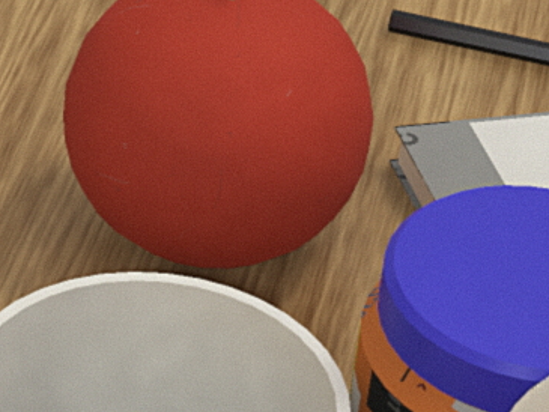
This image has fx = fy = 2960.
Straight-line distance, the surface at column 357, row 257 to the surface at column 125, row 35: 98 millimeters.
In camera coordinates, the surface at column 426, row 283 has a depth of 648 millimeters.
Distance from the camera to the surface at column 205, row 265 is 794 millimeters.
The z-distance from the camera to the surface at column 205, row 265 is 794 millimeters.
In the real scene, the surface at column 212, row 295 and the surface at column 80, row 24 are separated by 240 millimeters, point to point.
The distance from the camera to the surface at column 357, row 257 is 824 millimeters.
